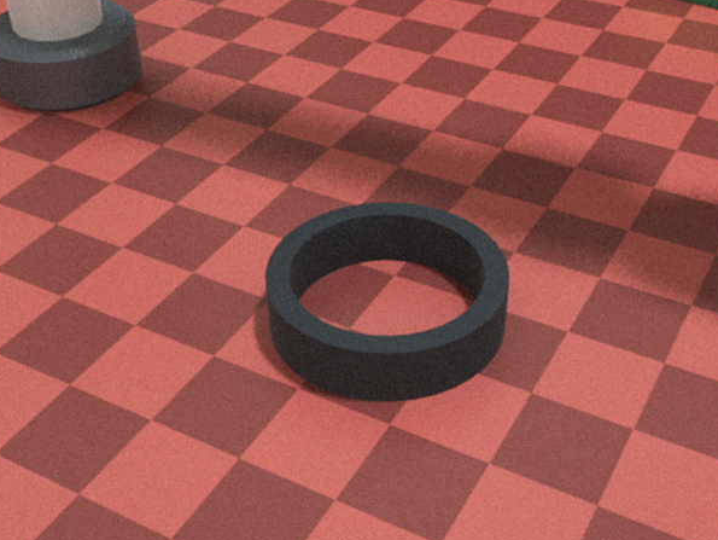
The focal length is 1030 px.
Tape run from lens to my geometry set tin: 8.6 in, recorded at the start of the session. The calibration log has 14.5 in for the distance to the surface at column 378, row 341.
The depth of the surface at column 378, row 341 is 14.5 in.
